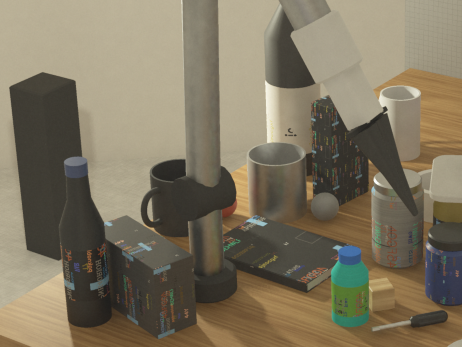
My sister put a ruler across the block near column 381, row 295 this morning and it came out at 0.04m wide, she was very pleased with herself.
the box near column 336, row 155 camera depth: 2.62m.
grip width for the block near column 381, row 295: 0.04m.
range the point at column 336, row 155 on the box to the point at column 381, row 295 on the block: 0.38m.
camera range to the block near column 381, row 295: 2.32m.
